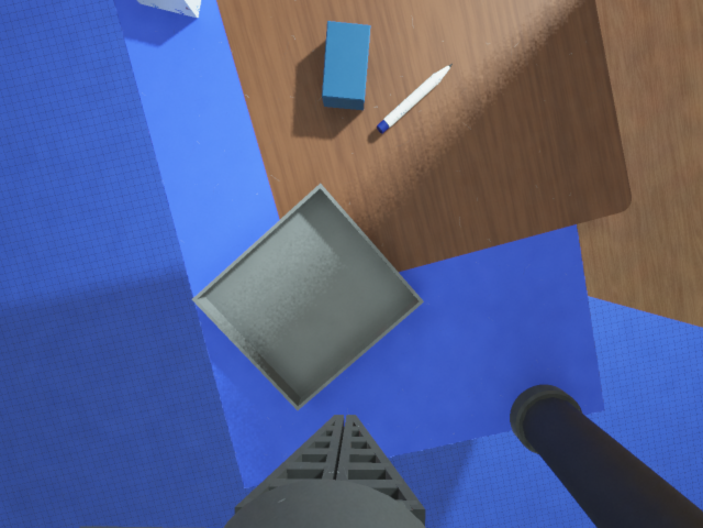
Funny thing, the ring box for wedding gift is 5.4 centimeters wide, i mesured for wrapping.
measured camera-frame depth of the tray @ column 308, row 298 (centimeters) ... 43.5
